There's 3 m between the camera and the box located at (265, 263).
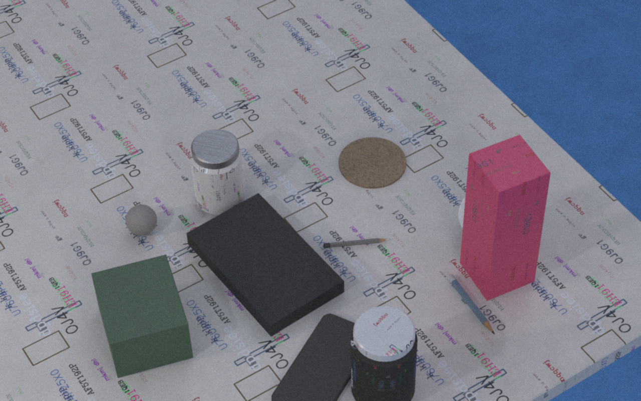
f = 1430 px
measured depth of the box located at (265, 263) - 3 m
